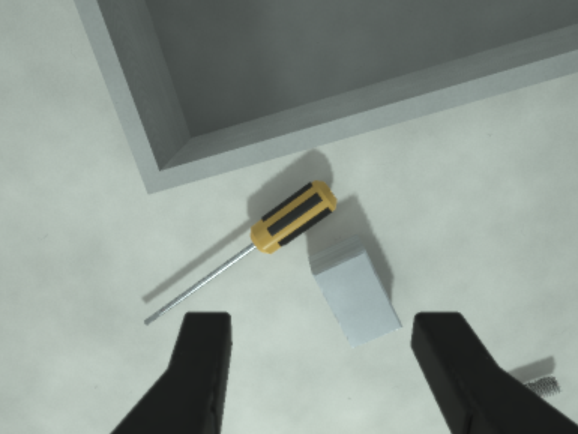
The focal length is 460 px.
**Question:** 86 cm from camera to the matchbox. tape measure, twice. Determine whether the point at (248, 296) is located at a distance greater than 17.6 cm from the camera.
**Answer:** Yes

